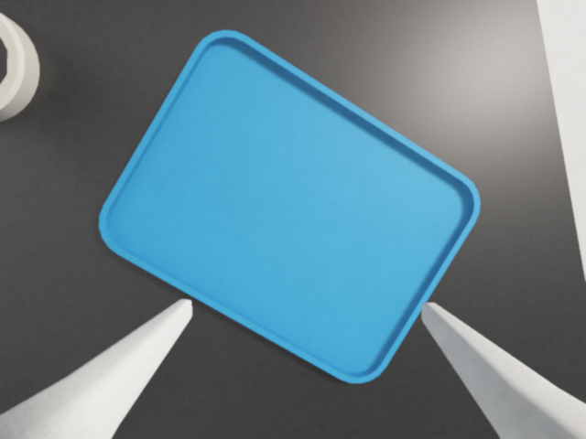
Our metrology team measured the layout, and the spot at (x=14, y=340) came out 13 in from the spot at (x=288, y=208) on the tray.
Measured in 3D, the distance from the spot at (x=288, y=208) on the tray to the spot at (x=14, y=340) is 13 in.
